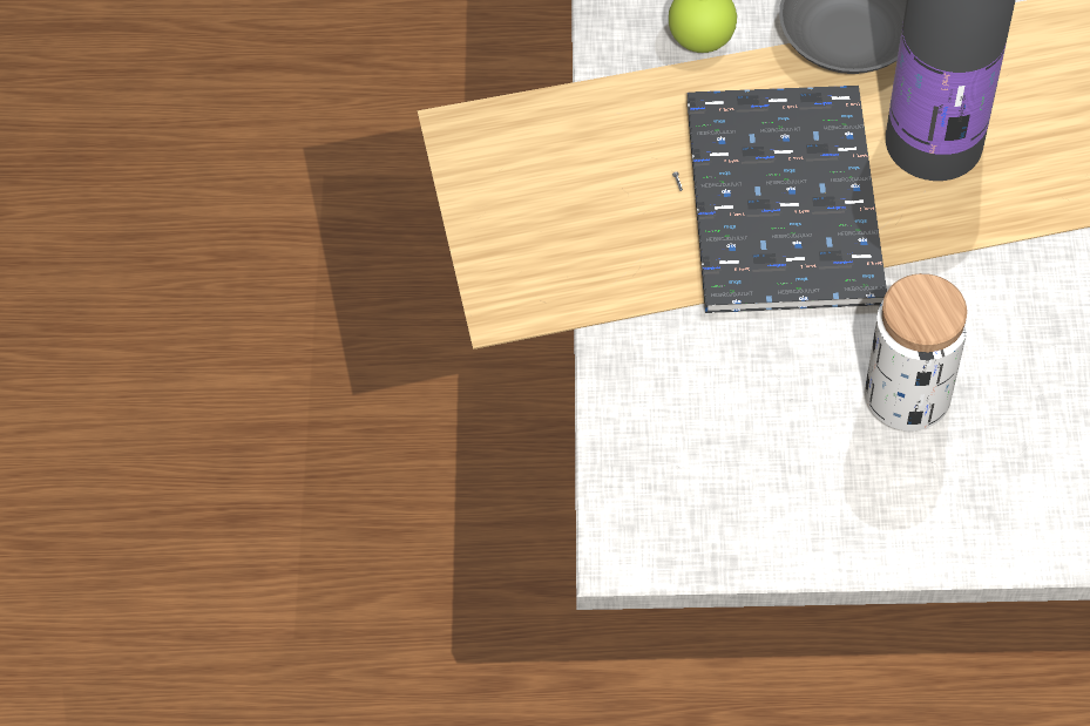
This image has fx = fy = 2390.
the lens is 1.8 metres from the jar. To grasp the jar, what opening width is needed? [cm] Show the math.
Distance from the camera = 180.0 cm (from the question)
Opposite edges: (873, 343), (960, 360)
Span in the image = √((960 - 873)² + (360 - 343)²) = 89 px
True span = distance from the camera × span in the image / focal length = 180.0 × 89 / 2390 = 6.7 cm
